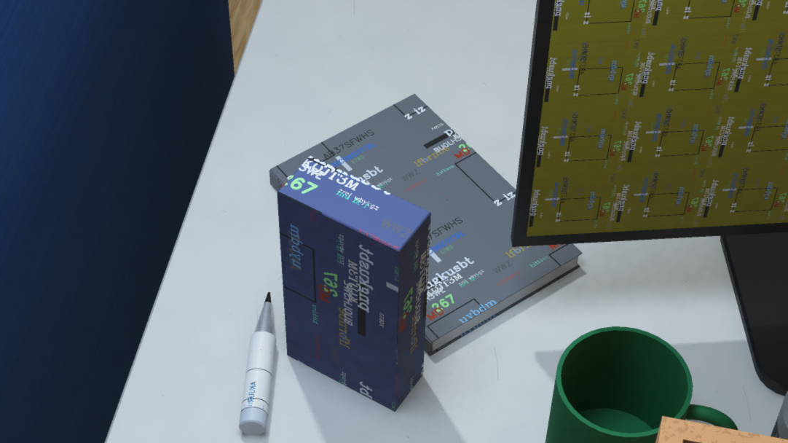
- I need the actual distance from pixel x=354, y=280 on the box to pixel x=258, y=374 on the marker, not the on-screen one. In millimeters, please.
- Approx. 125 mm.
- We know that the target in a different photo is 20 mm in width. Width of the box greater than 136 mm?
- No.
